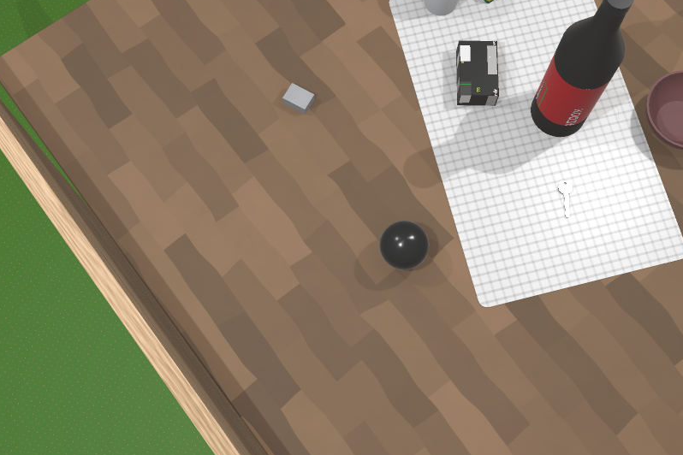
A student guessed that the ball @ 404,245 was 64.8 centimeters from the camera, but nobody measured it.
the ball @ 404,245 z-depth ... 117.2 centimeters
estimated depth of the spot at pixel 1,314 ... 192 centimeters
